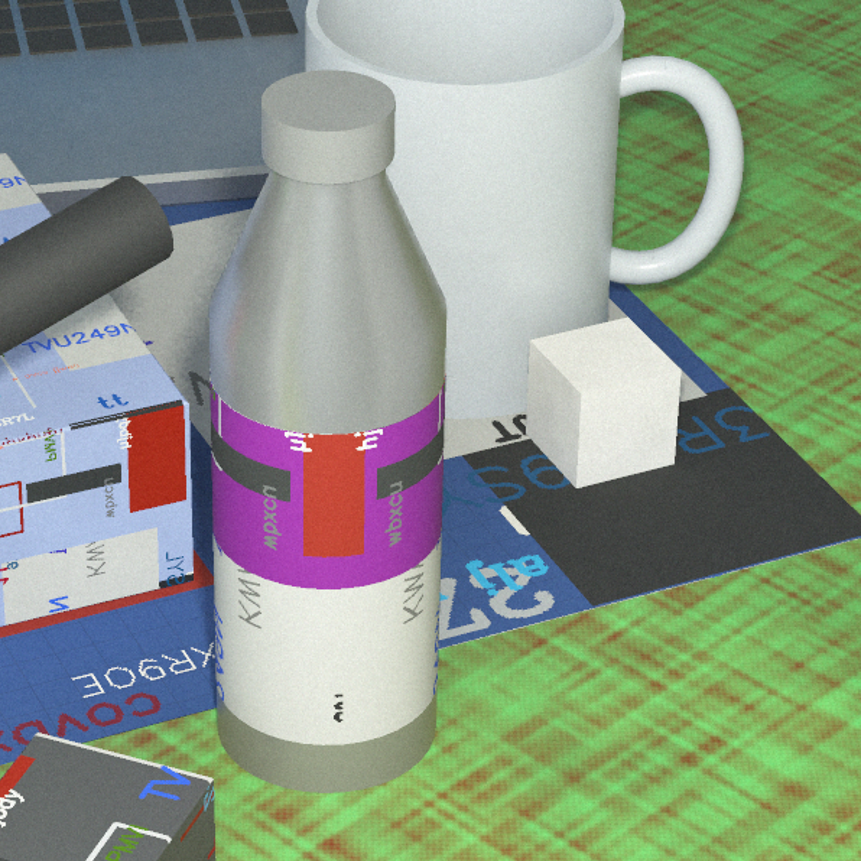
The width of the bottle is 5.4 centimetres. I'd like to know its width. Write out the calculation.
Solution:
Real size = 5.4 cm (from the question)
No estimate is needed, so the answer is 5.4 cm.
